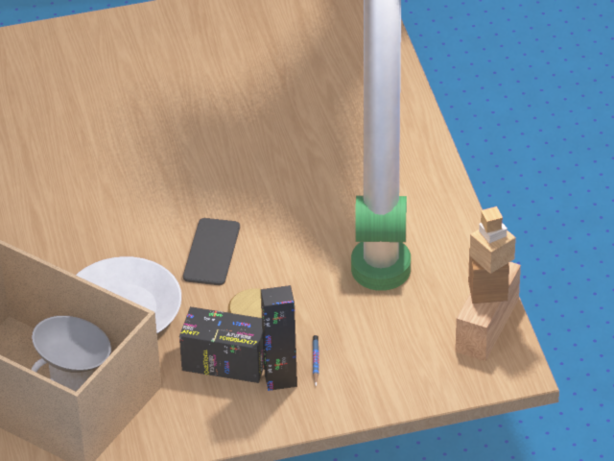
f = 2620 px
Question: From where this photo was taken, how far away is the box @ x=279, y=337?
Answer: About 13.1 ft

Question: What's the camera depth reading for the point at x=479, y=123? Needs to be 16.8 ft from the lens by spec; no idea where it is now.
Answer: About 17.8 ft

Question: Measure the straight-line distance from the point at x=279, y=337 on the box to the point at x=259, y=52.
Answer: About 2.7 ft

